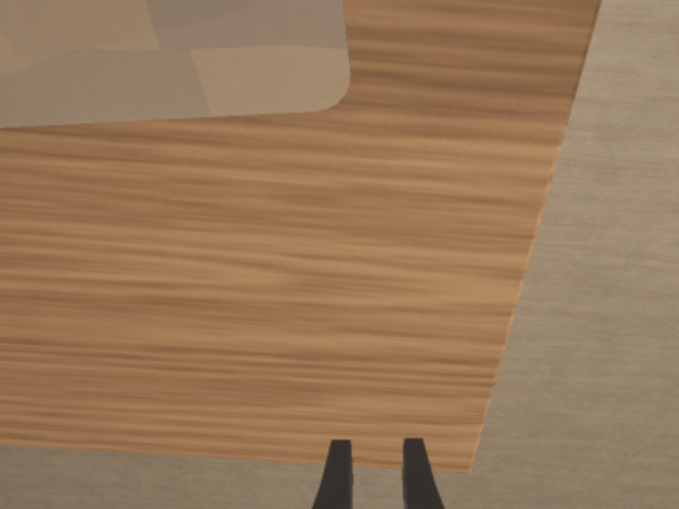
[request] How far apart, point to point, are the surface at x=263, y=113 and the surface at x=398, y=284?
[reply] About 8.3 cm
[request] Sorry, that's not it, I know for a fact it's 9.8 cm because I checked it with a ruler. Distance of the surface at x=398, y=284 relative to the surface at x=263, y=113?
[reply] 9.8 cm
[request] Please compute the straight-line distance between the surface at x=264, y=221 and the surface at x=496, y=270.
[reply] About 10.1 cm
